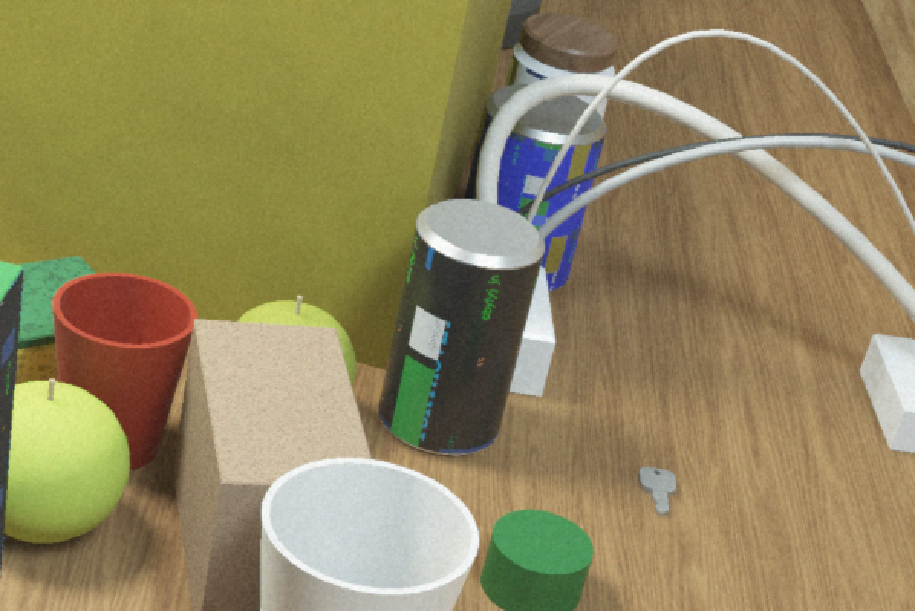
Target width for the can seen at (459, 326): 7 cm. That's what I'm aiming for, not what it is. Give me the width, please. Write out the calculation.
Depth: about 94.5 cm
Endpoints: (398, 313), (520, 343)
Apparent size = sqrt((520 - 398)^2 + (343 - 313)^2) = 126 px
Focal length: about 1860 px
Real size = depth * apparent size / focal length = 94.5 * 126 / 1860 = 6.4 cm
